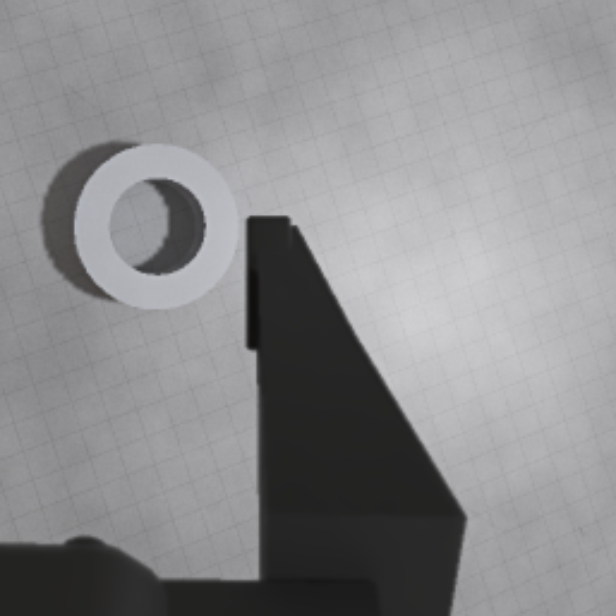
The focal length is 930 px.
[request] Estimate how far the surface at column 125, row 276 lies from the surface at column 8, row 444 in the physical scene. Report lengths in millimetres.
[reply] 70 mm
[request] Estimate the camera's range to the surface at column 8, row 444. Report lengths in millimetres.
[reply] 313 mm
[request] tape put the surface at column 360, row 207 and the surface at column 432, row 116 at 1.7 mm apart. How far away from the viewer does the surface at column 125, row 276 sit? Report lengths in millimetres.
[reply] 301 mm
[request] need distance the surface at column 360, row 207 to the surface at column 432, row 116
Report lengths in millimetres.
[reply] Roughly 45 mm. The 1.7 mm figure must have the wrong number or unit.
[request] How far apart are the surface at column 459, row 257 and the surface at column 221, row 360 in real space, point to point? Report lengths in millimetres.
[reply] 97 mm
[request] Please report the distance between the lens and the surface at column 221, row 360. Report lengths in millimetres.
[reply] 332 mm
